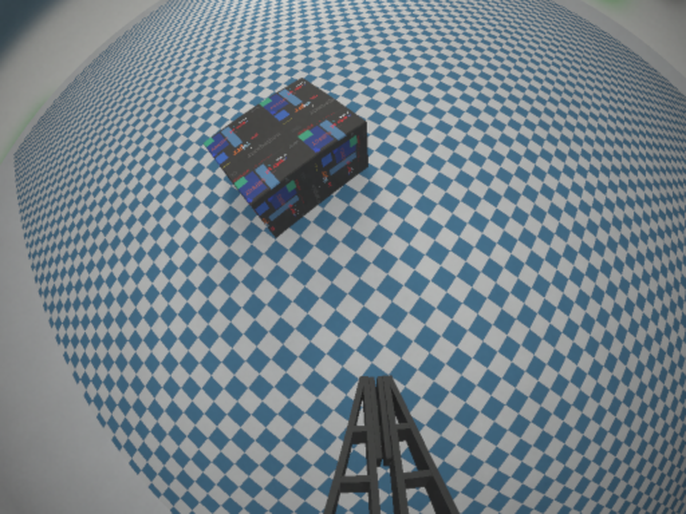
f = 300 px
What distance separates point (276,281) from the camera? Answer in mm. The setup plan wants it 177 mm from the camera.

232

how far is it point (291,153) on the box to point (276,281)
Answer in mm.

99

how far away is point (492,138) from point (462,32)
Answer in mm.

221

